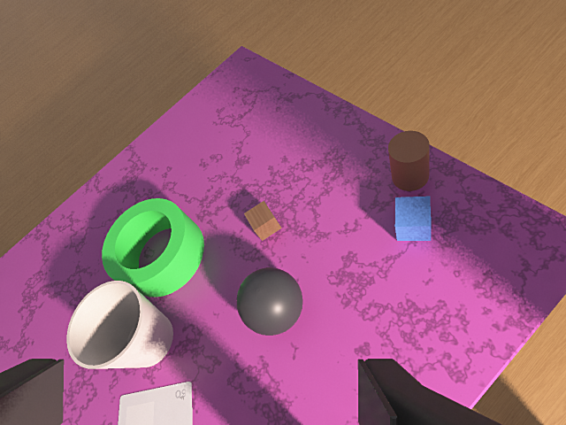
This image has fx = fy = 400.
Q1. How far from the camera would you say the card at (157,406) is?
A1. 0.416 m.

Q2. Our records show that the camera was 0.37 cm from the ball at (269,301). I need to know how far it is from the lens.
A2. I think there's been a mix-up: it looks like 0.368 m, not 0.37 cm.

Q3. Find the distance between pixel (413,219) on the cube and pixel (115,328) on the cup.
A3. 0.346 m.

